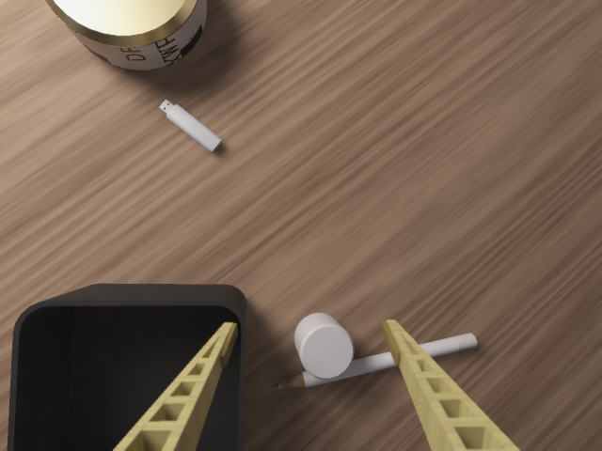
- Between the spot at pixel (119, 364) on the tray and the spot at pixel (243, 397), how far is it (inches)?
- 3.5 inches.
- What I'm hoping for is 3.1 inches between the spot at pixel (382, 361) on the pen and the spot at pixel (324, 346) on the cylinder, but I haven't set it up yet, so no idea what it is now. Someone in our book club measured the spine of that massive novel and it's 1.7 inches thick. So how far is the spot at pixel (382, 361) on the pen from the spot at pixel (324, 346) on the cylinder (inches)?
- 2.1 inches.
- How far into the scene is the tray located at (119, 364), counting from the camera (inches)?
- 8 inches.
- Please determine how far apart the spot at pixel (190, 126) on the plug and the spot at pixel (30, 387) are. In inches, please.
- 6.4 inches.
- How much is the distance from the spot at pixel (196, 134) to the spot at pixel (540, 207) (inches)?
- 10.1 inches.
